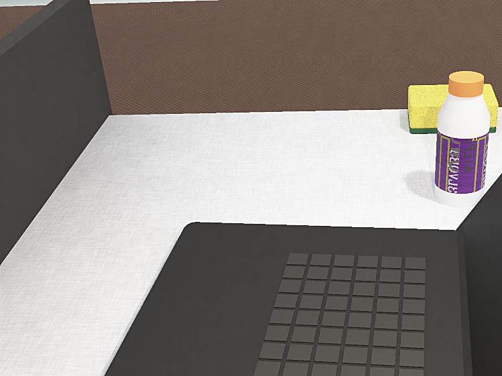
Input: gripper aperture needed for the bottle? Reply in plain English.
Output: It's about 4.5 centimetres across.
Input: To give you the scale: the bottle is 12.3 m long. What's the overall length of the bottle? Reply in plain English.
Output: It looks closer to 12.3 centimetres, so I'd double-check that 12.3 m.
